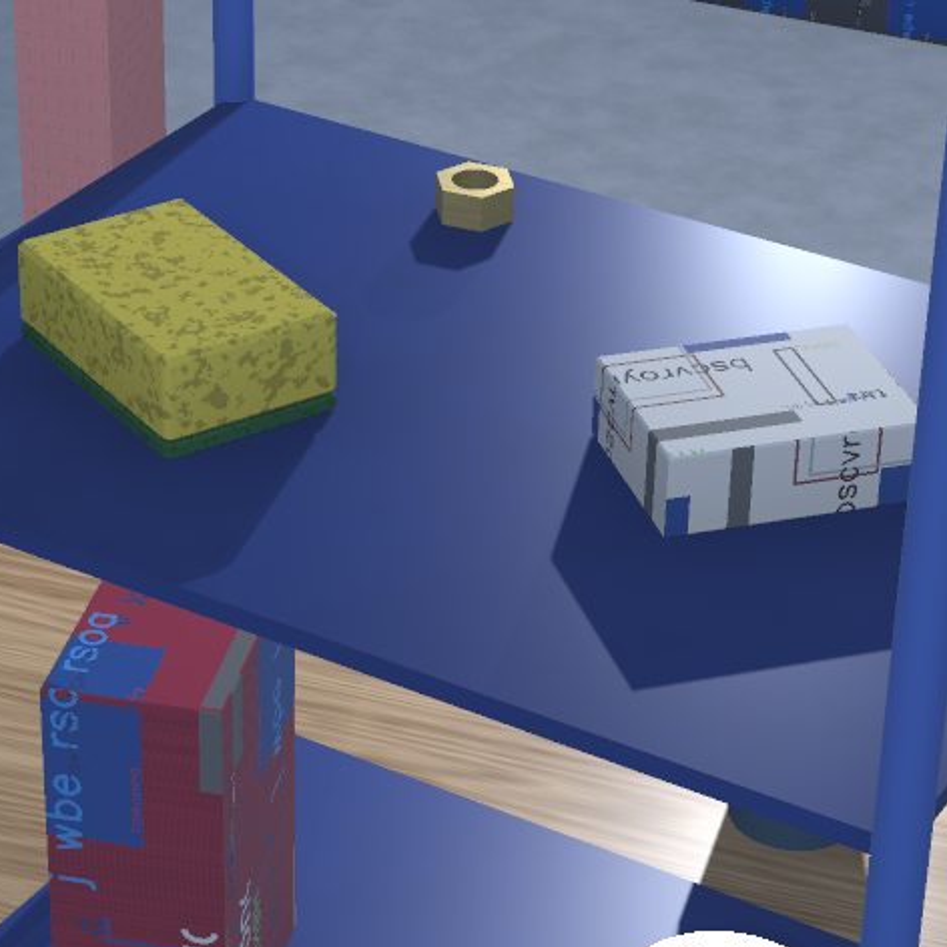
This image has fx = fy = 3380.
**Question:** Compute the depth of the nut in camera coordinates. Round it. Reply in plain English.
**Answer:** 119 cm.

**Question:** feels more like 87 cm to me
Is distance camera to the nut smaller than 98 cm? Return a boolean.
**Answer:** false

